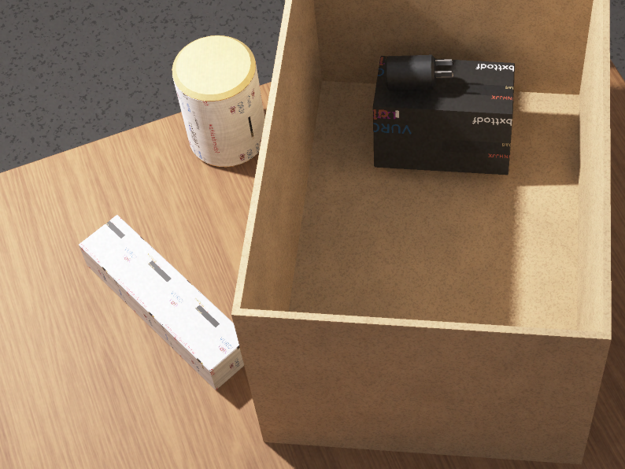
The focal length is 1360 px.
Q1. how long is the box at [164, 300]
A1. 0.18 m

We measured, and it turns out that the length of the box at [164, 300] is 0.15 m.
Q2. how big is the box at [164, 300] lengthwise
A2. 0.15 m

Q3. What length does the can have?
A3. 0.1 m

